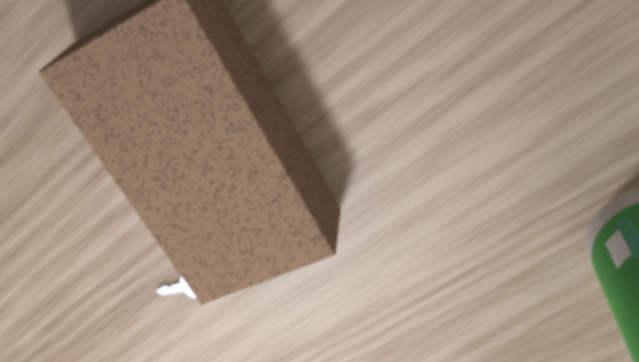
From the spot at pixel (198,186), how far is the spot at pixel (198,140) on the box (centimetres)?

3 cm.

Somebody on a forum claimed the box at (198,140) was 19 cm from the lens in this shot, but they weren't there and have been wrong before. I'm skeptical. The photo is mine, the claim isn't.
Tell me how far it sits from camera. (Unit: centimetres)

40 cm.

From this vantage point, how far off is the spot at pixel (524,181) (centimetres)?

45 cm.

